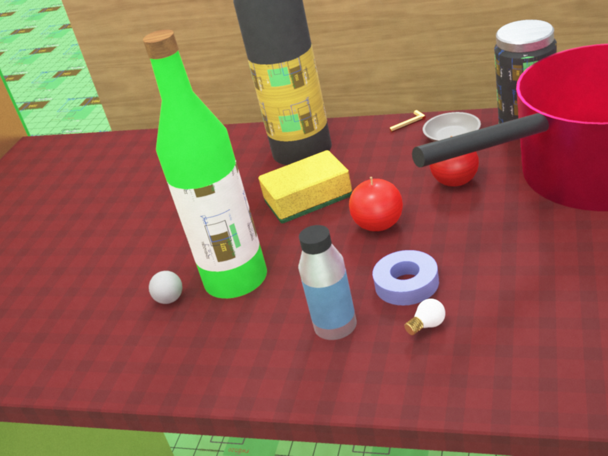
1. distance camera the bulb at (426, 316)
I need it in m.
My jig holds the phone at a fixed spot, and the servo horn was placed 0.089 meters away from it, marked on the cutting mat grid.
0.766
